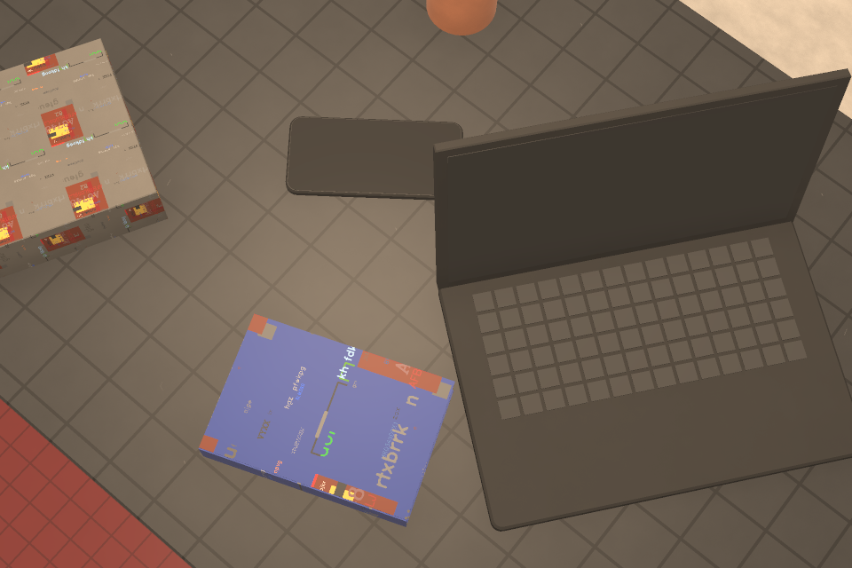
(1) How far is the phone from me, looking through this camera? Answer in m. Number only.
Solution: 1.138
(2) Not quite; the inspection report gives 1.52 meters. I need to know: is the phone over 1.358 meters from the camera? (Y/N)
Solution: Y.
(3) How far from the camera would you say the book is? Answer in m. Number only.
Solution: 1.383
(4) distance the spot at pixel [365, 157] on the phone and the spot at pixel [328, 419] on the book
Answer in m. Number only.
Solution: 0.327
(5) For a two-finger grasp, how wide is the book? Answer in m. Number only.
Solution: 0.165
